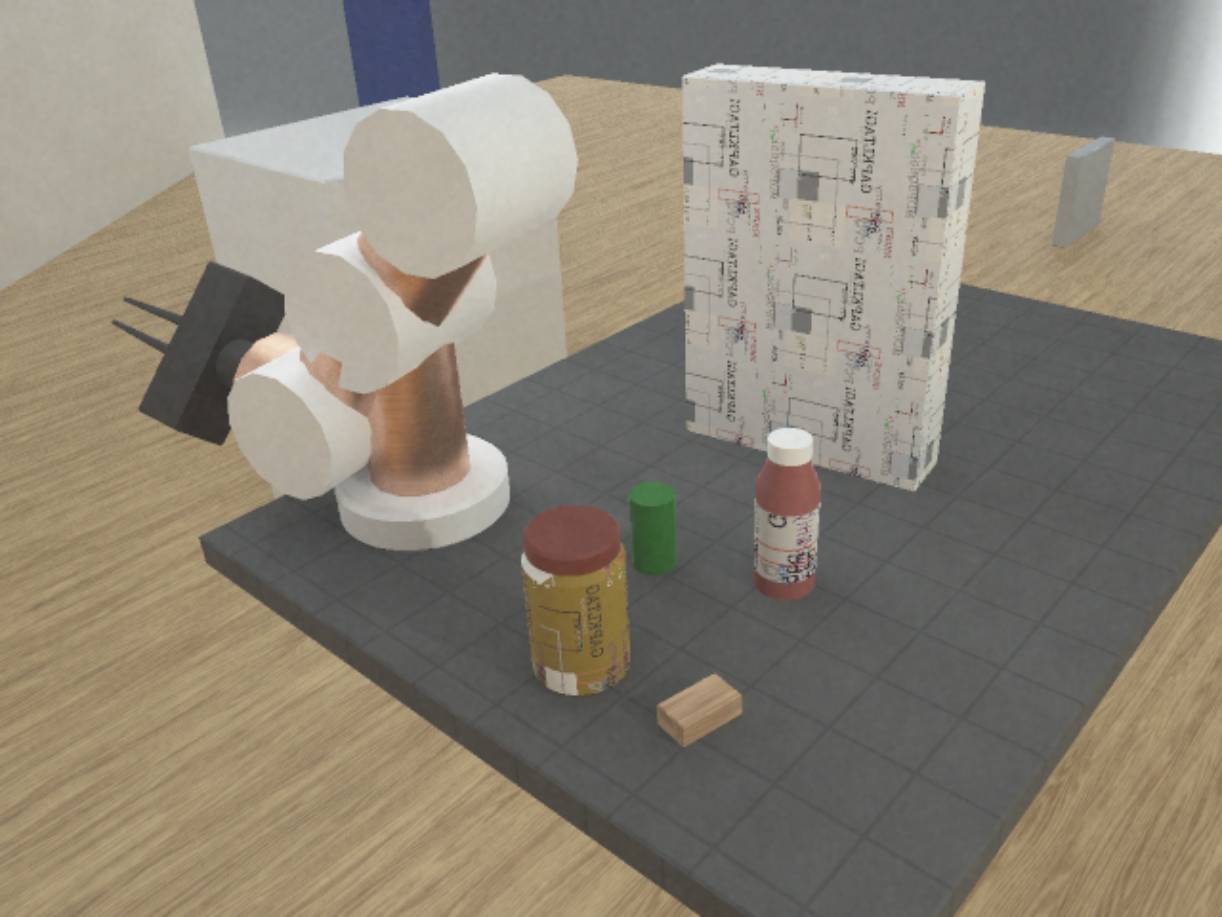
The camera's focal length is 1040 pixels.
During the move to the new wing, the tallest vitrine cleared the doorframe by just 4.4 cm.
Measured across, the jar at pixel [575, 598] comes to 6.2 cm.
